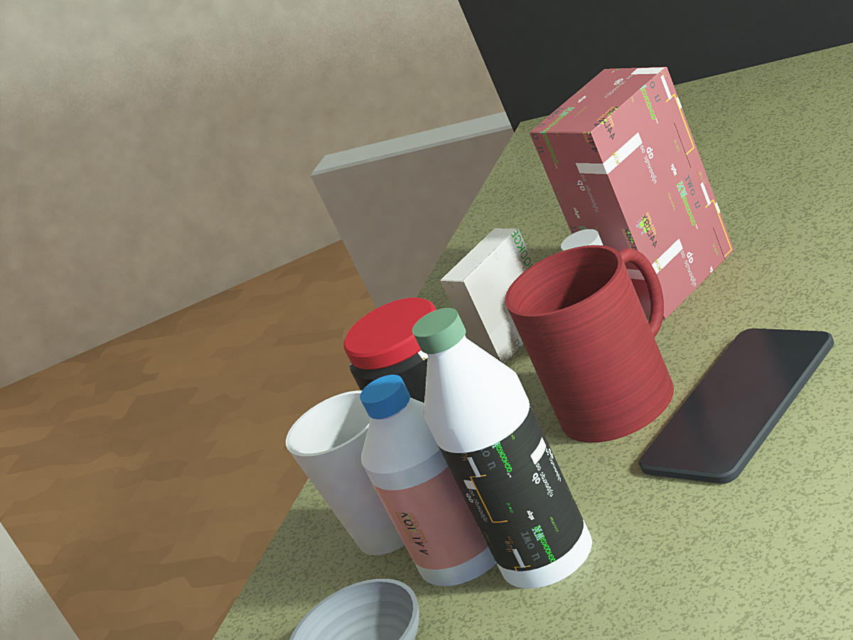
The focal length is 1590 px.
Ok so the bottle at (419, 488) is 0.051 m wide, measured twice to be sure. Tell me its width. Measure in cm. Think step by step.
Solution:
Physical size ≈ 5.1 cm (from the question)
No estimate is needed, so the answer is 5.1 cm.
